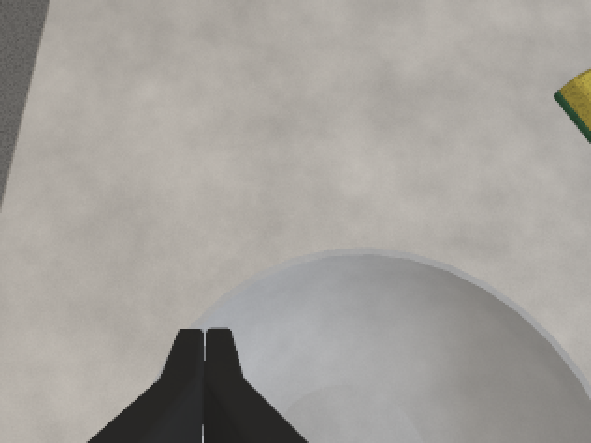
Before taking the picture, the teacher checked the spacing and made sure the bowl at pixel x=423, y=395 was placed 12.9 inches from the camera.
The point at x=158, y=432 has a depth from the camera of 4.1 inches.
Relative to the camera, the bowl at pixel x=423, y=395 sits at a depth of 12.9 inches.
